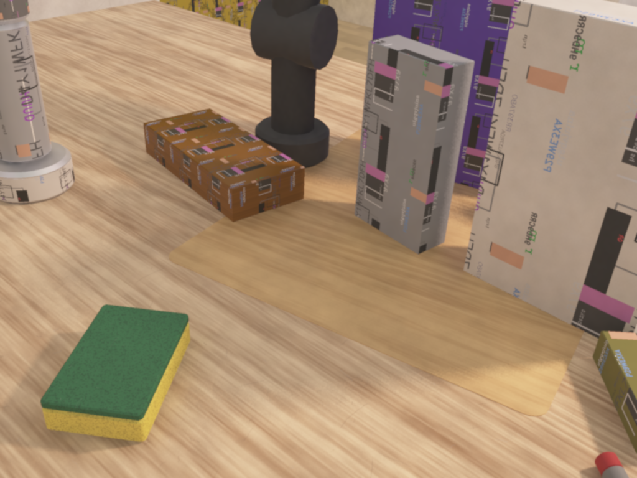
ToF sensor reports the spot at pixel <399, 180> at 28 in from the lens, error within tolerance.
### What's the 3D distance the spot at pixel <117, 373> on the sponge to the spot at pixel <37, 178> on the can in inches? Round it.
14

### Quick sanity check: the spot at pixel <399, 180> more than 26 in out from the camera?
Yes.

